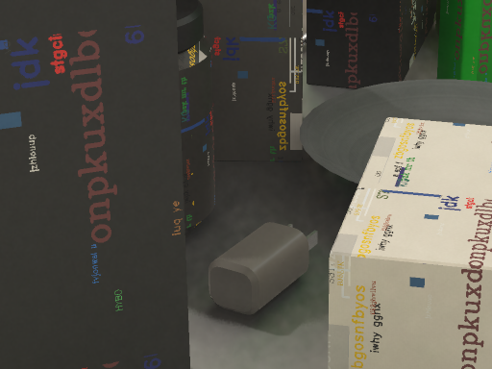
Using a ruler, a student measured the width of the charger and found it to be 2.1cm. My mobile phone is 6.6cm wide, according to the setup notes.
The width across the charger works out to 2.1cm.
